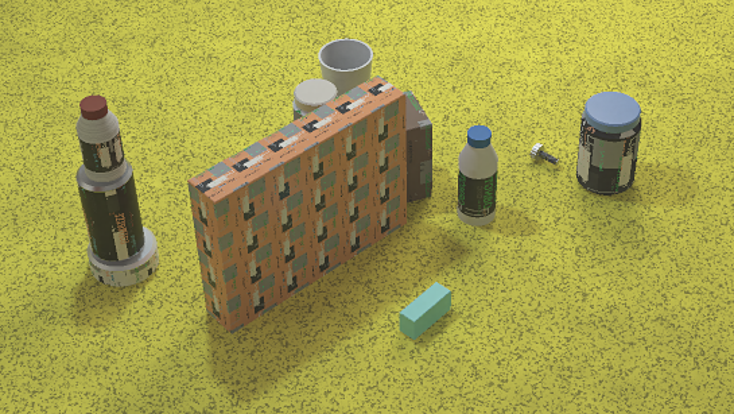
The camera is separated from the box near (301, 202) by 163 cm.
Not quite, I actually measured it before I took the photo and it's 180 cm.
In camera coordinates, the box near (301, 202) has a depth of 180 cm.
